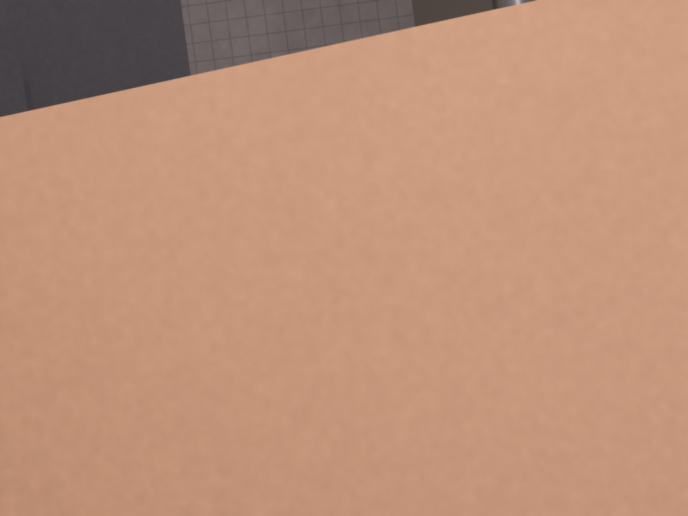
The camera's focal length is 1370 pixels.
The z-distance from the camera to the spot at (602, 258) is 55 cm.
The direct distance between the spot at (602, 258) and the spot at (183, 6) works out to 342 cm.
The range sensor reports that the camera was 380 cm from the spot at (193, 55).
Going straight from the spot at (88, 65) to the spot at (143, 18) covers 11 cm.
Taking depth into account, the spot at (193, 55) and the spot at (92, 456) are 310 cm apart.
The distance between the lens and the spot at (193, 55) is 380 cm.
